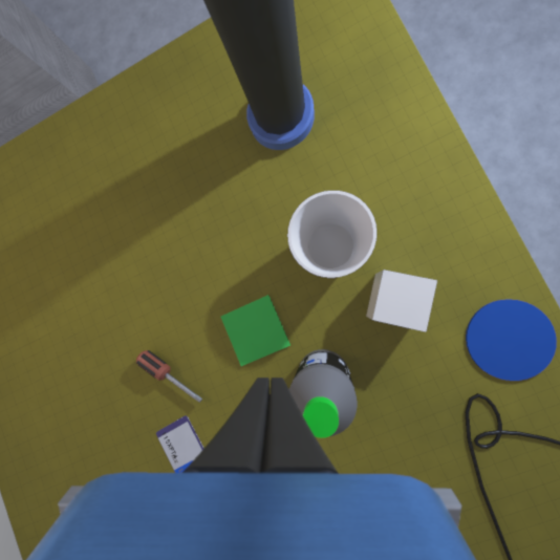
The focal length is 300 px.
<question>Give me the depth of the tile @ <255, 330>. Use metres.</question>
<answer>About 0.402 m</answer>
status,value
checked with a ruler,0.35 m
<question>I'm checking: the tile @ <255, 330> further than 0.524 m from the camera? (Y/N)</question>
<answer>N</answer>
